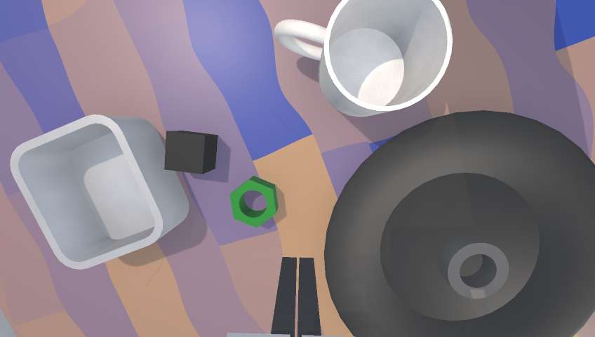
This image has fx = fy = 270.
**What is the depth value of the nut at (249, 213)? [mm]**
245

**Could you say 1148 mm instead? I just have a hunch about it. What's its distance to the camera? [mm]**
245

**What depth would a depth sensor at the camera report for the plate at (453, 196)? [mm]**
246

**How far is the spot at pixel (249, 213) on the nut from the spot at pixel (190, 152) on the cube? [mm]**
75

